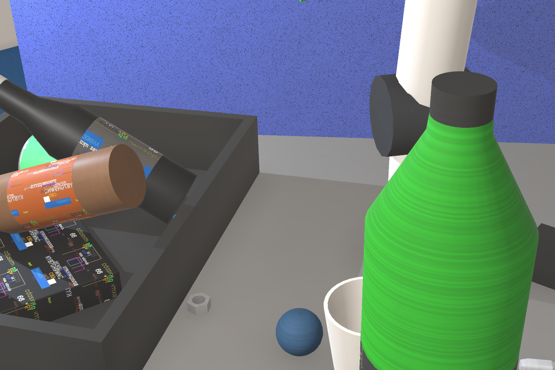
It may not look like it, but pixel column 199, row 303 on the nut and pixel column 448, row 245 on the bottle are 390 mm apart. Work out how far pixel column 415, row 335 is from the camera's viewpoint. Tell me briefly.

399 mm.

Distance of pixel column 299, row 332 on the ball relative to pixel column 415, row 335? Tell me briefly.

I get 260 mm.

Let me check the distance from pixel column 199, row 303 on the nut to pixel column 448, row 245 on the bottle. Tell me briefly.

390 mm

